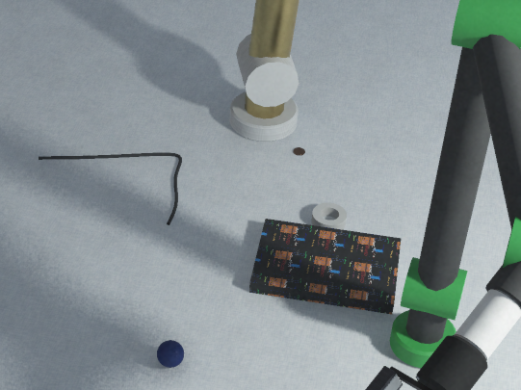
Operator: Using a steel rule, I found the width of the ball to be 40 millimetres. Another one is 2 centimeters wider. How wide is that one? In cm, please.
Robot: 6 centimeters
